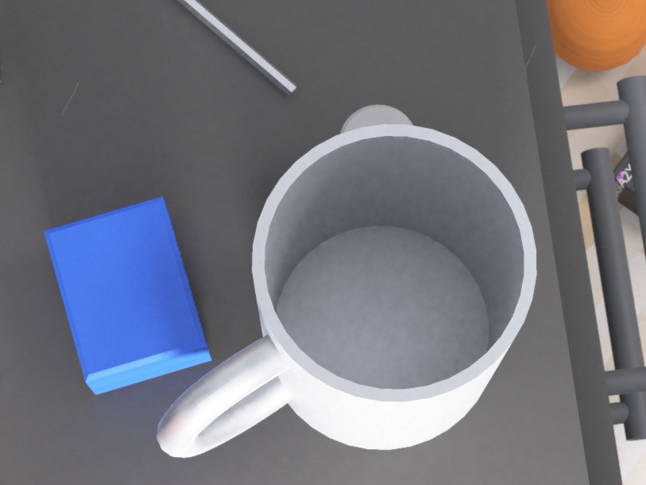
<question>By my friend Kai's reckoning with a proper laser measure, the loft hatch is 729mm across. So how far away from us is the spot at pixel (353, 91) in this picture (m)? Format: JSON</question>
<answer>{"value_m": 0.529}</answer>
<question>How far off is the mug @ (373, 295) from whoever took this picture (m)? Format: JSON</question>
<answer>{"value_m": 0.511}</answer>
